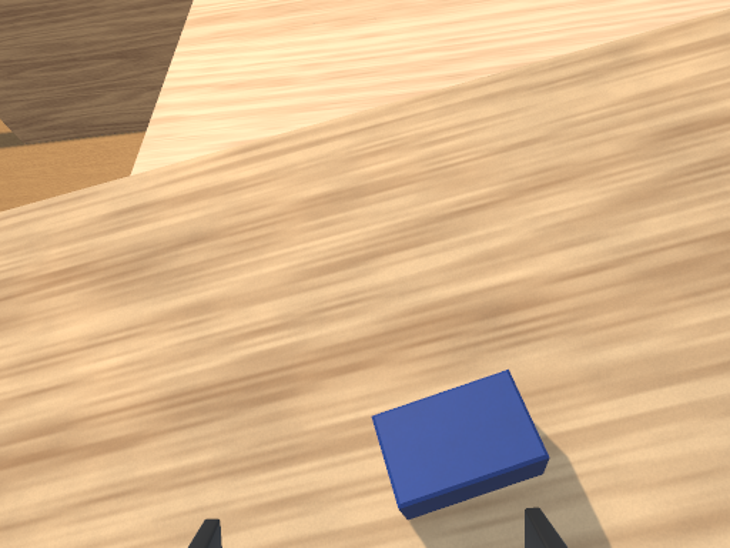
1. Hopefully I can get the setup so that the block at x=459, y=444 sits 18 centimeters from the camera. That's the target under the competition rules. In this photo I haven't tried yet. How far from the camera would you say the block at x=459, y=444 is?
16.3 centimeters
